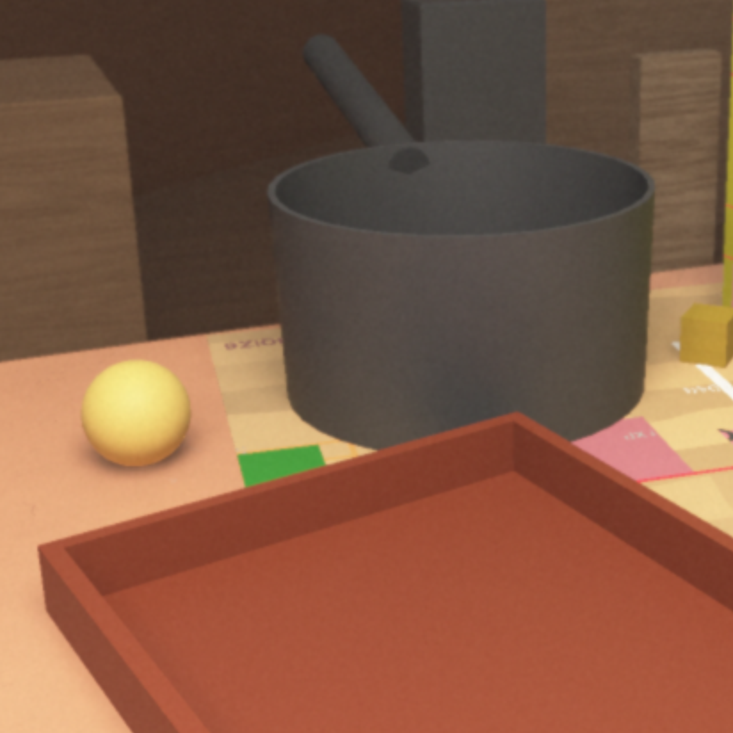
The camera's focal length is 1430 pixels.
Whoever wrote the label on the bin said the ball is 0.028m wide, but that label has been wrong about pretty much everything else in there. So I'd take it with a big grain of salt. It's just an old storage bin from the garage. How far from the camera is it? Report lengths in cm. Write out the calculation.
Real span ≈ 4.1 cm
Opposite edges: (80, 412), (189, 412)
Span in pixels = 189 - 80 = 109 px
Distance = focal length × real span / span in pixels = 1430 × 4.1 / 109 = 53.8 cm
